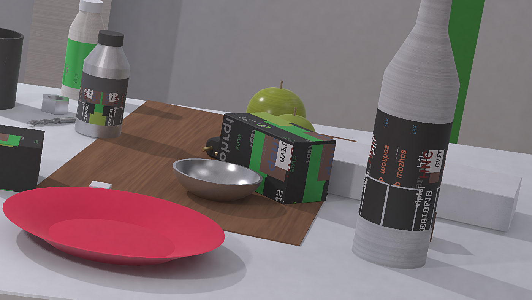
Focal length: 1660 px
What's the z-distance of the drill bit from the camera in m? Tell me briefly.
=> The drill bit sits about 1.99 meters away.
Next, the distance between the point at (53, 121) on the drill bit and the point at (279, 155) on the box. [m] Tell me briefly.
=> 0.33 meters
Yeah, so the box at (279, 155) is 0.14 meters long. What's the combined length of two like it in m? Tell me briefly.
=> It works out to 0.28 meters.
